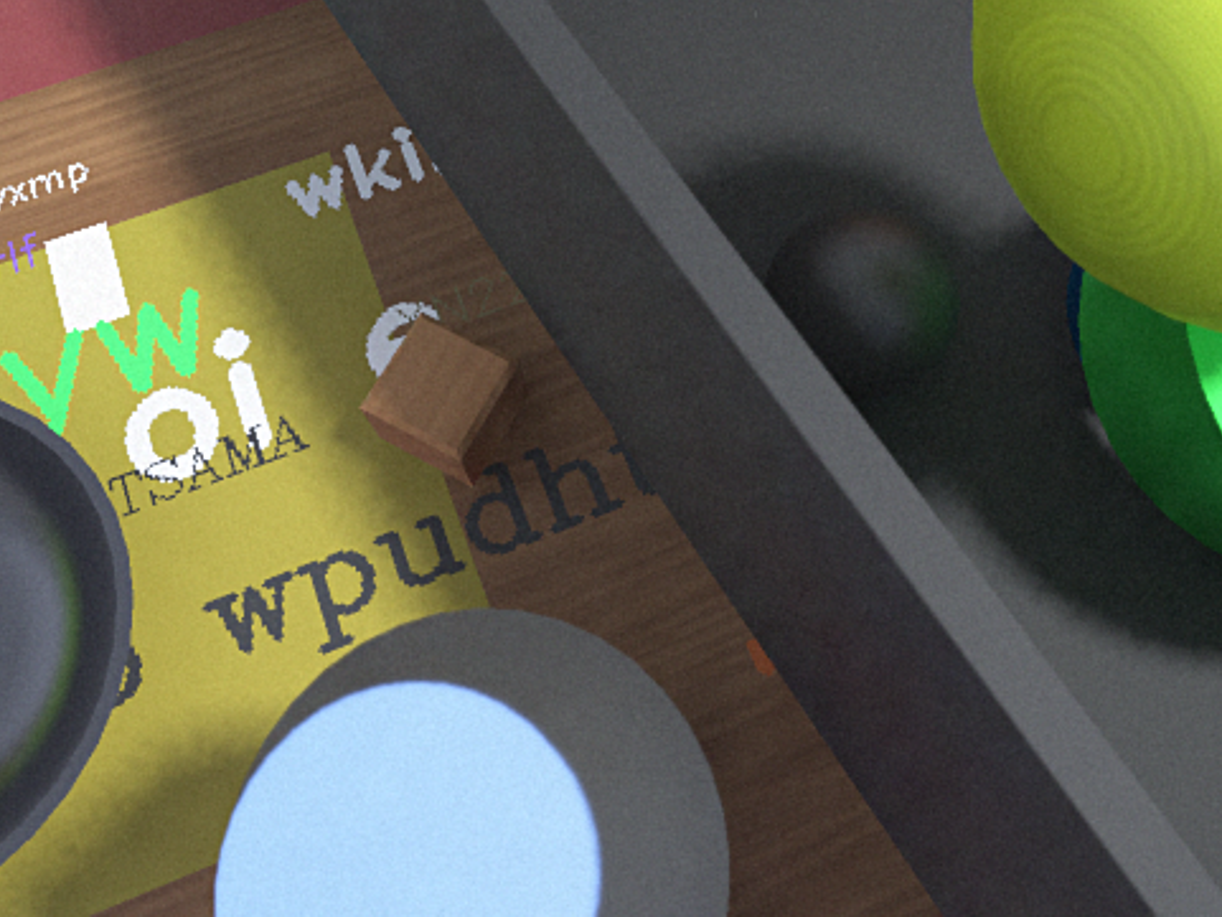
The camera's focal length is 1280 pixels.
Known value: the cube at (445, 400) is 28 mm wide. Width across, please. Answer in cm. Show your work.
True span ≈ 2.8 cm (your figure)
There's nothing to calculate: the width is 2.8 cm.
